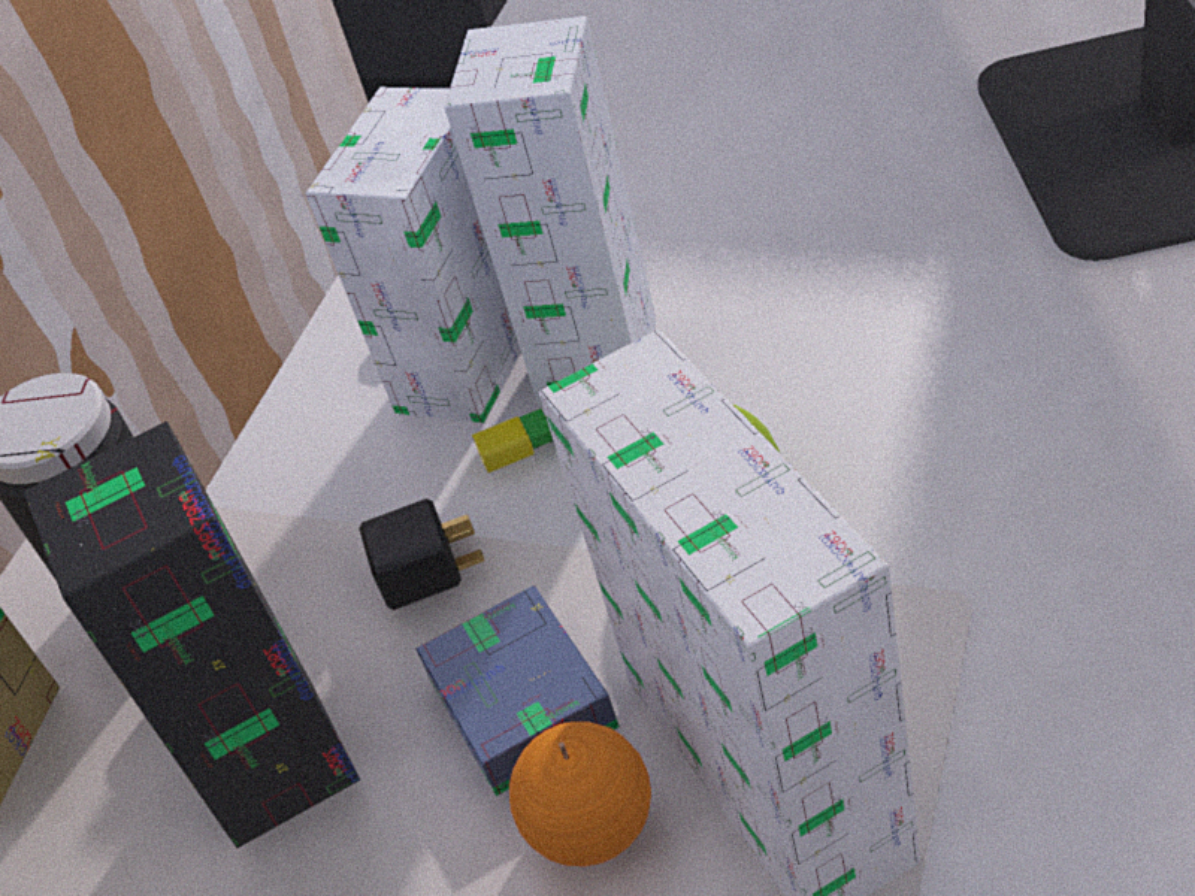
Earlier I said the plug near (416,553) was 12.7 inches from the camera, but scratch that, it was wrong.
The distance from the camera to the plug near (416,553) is 33 inches.
